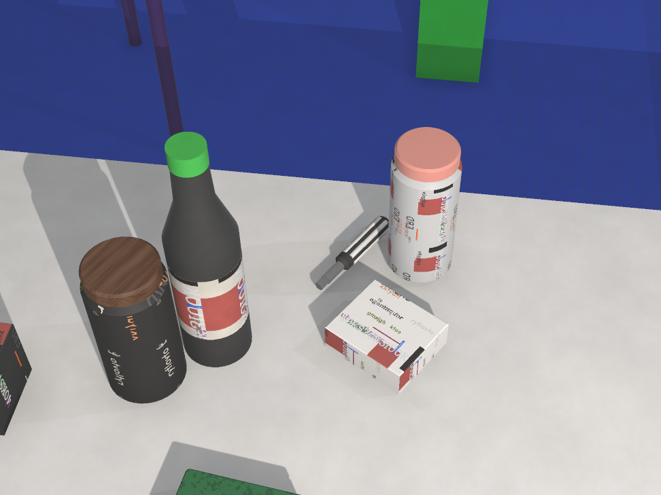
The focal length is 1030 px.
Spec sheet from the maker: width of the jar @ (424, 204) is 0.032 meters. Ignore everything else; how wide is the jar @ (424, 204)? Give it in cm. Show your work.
Actual size = 3.2 cm, as given
Answer: 3.2 cm
